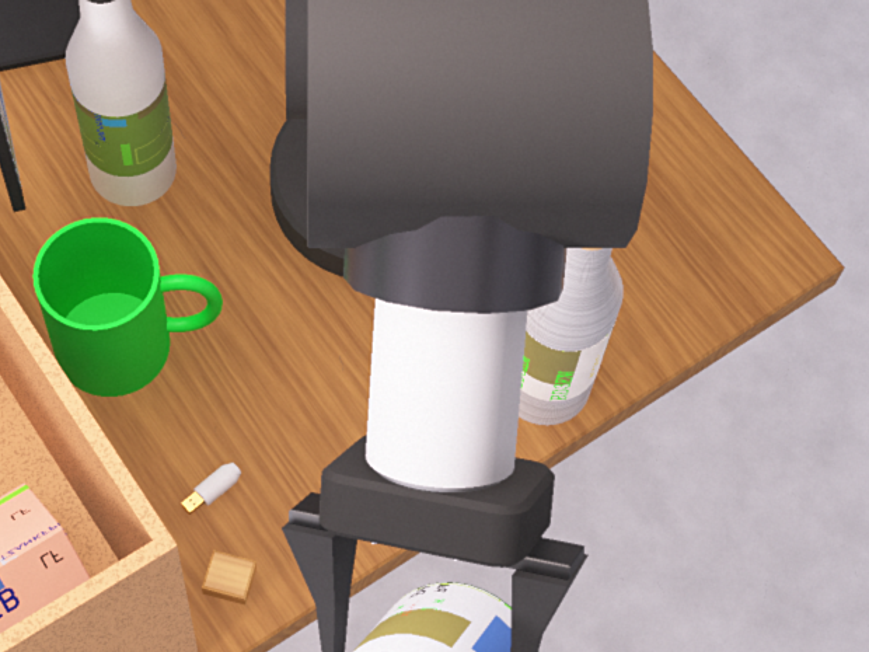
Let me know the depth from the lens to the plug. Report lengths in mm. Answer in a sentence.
The camera sees the plug at a depth of 1163 mm.
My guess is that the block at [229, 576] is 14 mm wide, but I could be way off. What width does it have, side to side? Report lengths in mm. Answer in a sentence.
The physical width of the block at [229, 576] comes out to 28 mm.
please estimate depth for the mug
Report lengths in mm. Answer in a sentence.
The z-distance from the camera to the mug is 1224 mm.
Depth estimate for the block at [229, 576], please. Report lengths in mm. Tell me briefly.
The depth at the block at [229, 576] is 1134 mm.
